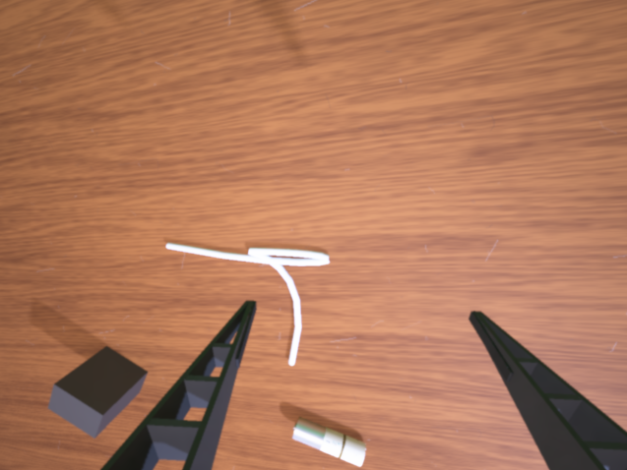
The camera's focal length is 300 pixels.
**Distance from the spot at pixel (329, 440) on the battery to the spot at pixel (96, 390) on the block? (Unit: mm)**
218 mm

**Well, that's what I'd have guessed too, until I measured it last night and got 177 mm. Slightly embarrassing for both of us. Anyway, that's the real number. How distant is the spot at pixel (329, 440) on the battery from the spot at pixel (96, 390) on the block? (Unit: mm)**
177 mm

